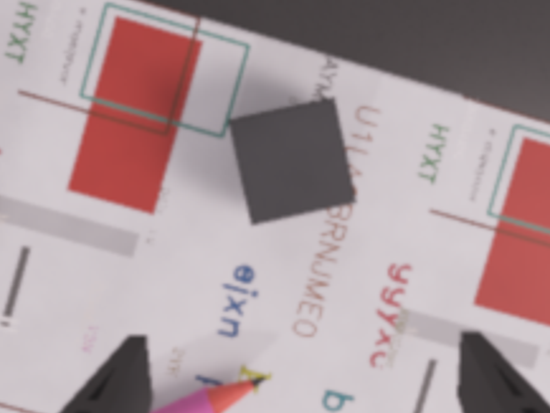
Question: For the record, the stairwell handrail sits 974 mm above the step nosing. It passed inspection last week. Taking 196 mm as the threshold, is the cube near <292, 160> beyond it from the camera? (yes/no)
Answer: yes

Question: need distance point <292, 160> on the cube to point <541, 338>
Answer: 177 mm

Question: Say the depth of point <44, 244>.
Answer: 342 mm

